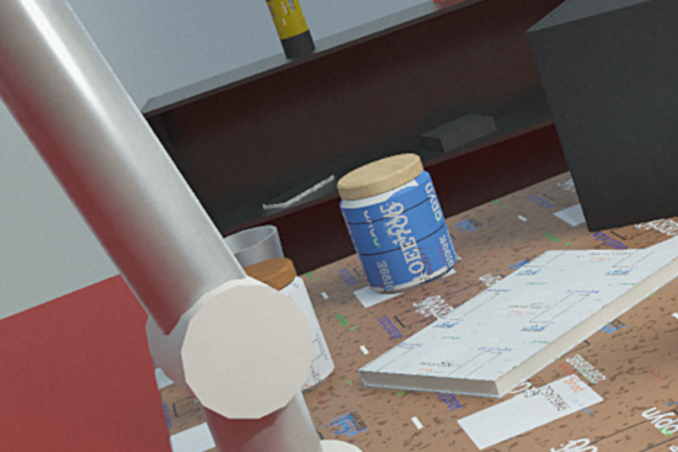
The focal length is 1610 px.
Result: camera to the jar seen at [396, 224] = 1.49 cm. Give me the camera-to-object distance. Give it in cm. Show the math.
1.49 cm can't be right, so I'll go by the picture.
True size ≈ 8.7 cm
Edges: (352, 240), (441, 209)
Size in the image = sqrt((441 - 352)^2 + (240 - 209)^2) = 94 px
Depth = focal length * true size / size in the image = 1610 * 8.7 / 94 = 149.0 cm
